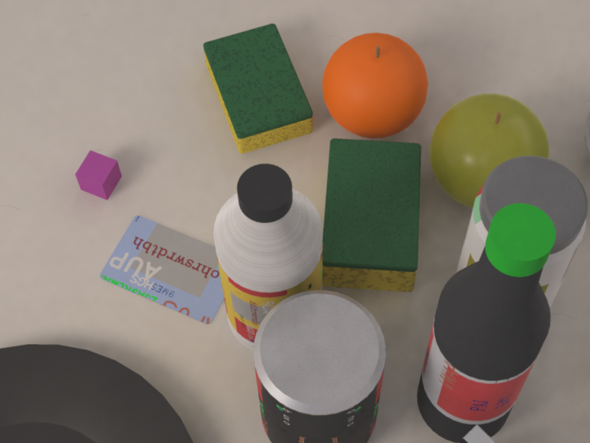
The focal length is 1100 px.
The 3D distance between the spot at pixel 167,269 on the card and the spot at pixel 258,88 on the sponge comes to 0.148 m.
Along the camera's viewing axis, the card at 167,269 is 0.757 m out.
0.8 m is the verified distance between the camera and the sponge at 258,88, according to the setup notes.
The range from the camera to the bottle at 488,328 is 0.561 m.
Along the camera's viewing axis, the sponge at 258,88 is 0.8 m out.
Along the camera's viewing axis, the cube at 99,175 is 0.773 m out.
